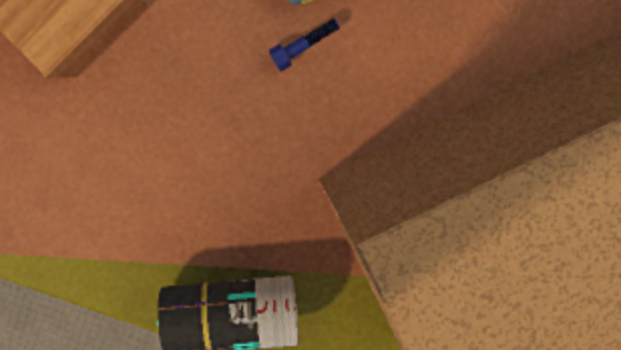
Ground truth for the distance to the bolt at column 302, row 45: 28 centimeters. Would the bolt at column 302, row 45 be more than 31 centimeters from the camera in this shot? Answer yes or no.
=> no
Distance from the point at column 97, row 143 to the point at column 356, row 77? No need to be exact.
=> about 13 centimeters
